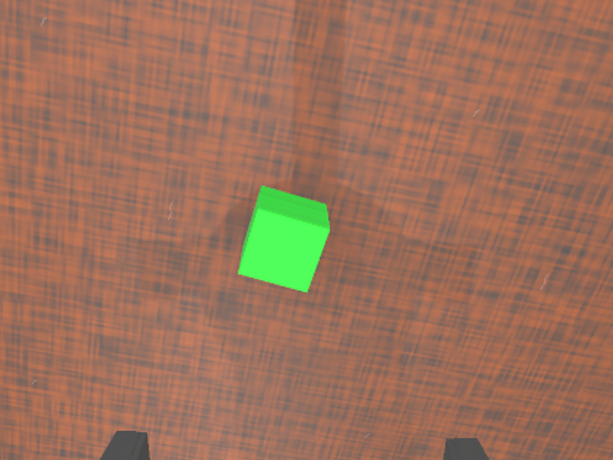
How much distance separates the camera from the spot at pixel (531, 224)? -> Roughly 34.9 centimeters.
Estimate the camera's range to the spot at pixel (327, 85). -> Roughly 31.5 centimeters from the viewpoint.
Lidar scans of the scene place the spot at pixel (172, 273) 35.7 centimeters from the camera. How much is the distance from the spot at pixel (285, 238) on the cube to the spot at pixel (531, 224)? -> 15.3 centimeters
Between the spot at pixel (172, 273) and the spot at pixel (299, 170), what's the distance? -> I get 10.4 centimeters.
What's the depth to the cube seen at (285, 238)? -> The depth is 30.6 centimeters.
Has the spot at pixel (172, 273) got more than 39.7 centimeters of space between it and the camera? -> No
